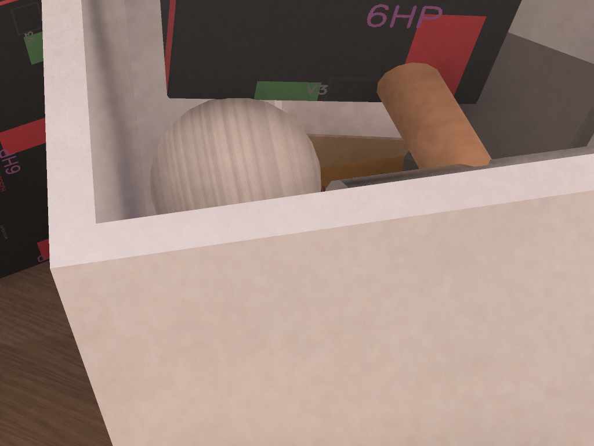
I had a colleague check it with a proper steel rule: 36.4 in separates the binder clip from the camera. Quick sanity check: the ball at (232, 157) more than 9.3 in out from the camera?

Yes

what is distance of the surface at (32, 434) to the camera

Looks like 19.4 in.

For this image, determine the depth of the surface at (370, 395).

It's about 14.7 in away.

